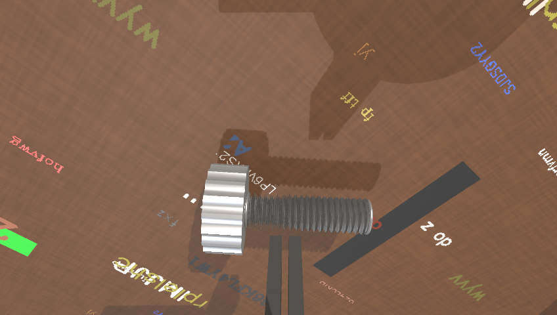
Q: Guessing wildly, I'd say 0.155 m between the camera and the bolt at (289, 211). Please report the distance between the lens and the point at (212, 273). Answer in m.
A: 0.209
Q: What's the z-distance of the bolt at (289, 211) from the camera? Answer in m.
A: 0.152
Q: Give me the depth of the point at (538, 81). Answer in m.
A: 0.143
